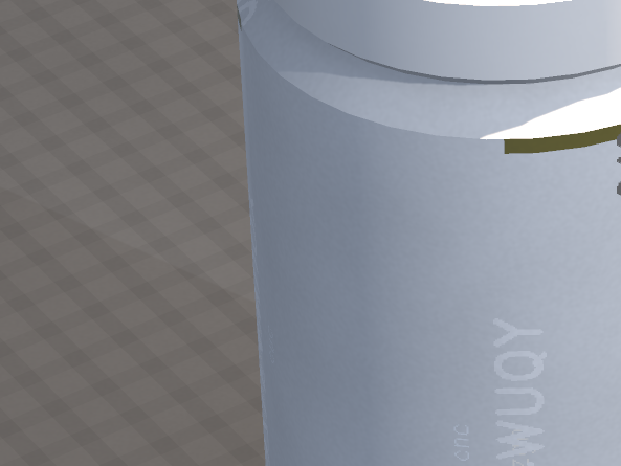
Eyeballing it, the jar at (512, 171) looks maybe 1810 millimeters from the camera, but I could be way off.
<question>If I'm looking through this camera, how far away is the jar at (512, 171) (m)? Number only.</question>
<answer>0.556</answer>
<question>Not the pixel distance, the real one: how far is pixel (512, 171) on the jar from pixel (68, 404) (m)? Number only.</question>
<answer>0.152</answer>
